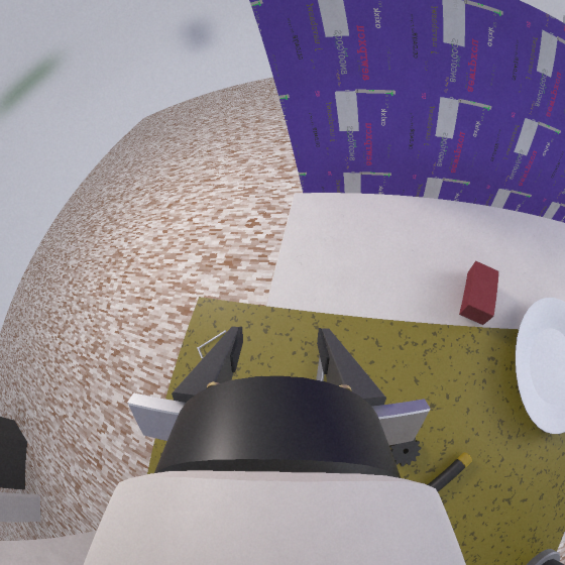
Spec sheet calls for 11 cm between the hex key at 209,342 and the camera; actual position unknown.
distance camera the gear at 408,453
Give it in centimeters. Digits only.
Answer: 21.2
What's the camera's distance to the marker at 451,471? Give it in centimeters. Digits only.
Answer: 18.1
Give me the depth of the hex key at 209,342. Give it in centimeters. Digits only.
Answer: 35.3
